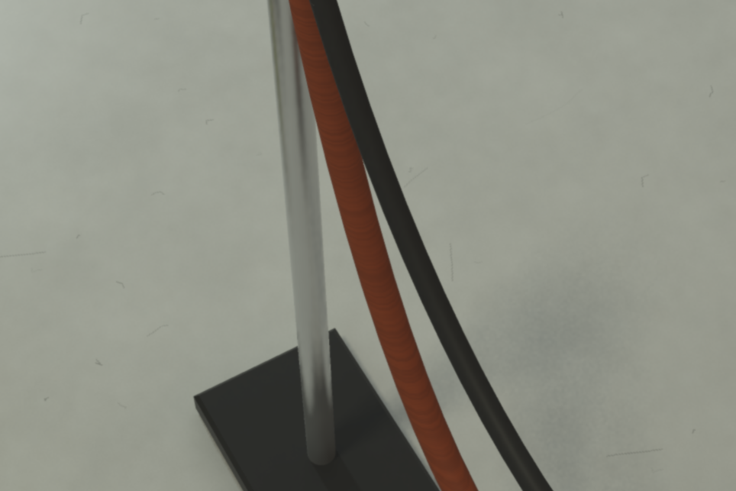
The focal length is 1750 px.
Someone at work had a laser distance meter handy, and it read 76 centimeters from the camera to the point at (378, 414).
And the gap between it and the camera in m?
The depth is 0.76 m.

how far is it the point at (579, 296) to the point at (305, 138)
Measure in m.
I get 0.285 m.

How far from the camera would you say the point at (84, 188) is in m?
The depth is 0.848 m.

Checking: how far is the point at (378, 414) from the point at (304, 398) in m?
It comes to 0.065 m.

